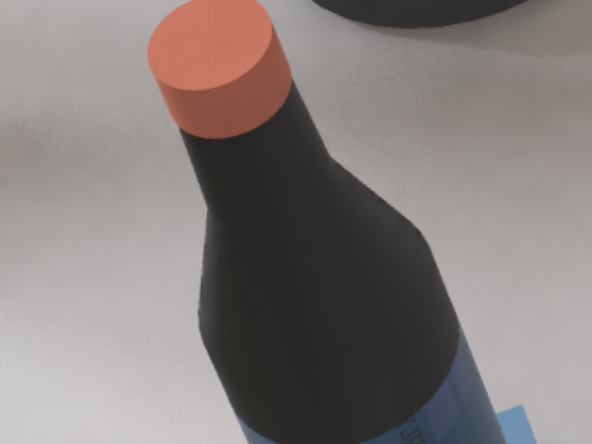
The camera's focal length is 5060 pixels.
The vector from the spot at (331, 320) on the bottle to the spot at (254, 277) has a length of 0.021 m.
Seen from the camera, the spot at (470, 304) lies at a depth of 1.402 m.
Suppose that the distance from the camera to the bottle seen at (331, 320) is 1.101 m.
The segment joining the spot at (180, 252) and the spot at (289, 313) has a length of 0.223 m.
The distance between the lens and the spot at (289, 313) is 1.1 m.
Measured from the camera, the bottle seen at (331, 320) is 1.101 m away.
